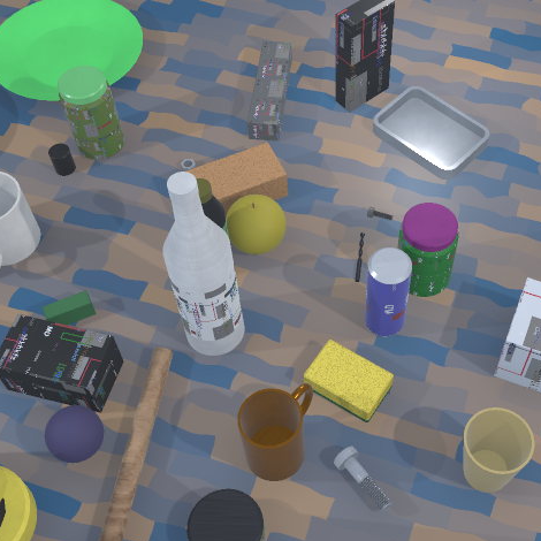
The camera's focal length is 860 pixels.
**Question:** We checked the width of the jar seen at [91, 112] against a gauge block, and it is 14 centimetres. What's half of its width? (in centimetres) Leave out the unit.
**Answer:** 7

